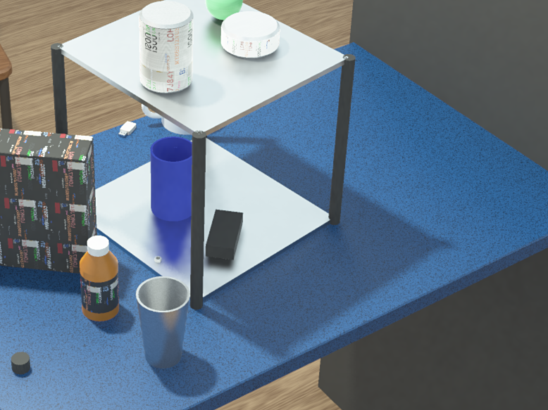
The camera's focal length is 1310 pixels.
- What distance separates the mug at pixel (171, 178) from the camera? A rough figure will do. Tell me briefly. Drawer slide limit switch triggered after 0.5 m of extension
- 2 m.
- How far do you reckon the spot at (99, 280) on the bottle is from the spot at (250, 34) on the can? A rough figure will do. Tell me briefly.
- ~0.4 m
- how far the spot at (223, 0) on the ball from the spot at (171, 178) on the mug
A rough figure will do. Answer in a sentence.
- That's roughly 0.3 m.
